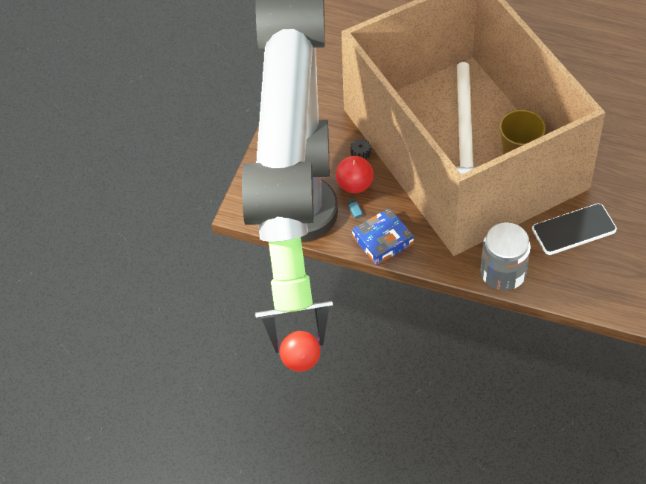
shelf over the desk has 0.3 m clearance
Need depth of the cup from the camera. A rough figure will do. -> 2.7 m.
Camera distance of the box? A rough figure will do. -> 2.5 m.
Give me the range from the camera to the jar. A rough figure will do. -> 2.4 m.
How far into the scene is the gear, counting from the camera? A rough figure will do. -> 2.7 m.
